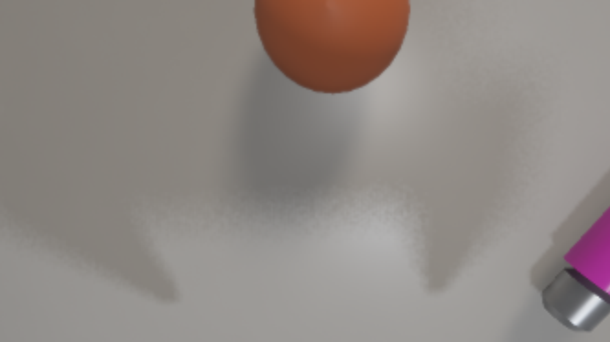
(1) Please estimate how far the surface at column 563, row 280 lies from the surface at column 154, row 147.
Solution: approx 12cm
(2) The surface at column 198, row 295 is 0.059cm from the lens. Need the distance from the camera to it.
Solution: Roughly 13cm. The 0.059cm figure must have the wrong number or unit.
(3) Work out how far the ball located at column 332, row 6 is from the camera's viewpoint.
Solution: Depth: 8cm.
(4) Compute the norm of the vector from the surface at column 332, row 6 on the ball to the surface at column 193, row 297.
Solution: Close to 9cm.
